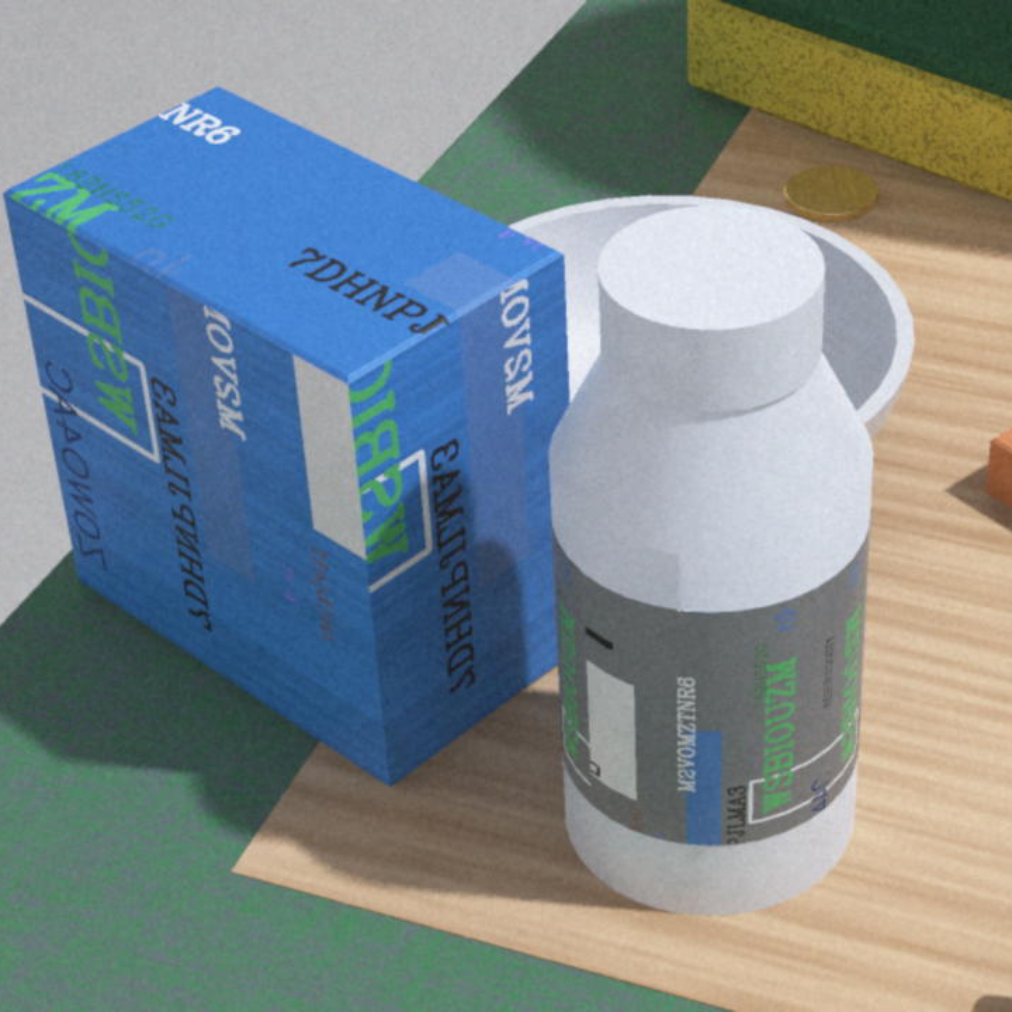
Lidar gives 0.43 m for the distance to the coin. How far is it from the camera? You said it's 0.43 m.
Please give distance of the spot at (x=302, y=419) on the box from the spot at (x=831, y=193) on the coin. I get 0.159 m.
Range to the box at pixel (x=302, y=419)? 0.294 m.
